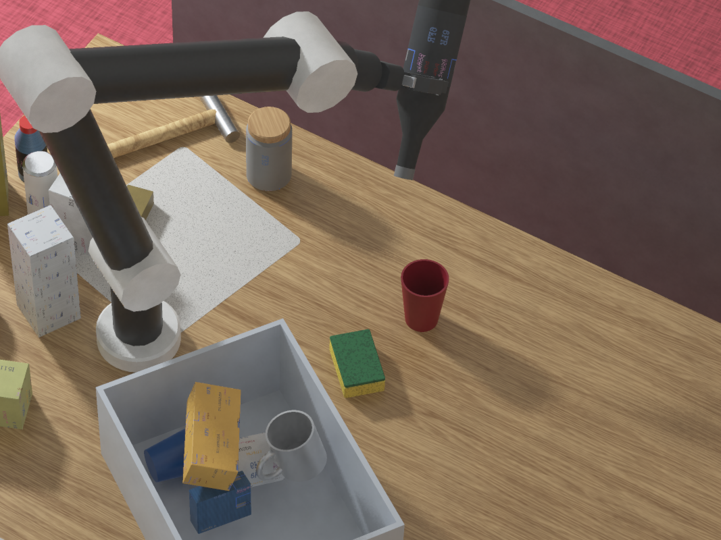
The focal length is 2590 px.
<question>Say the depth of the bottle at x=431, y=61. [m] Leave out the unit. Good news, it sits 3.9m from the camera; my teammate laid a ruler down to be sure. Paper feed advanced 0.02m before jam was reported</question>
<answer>3.9</answer>
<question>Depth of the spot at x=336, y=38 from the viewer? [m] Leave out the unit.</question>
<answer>4.49</answer>
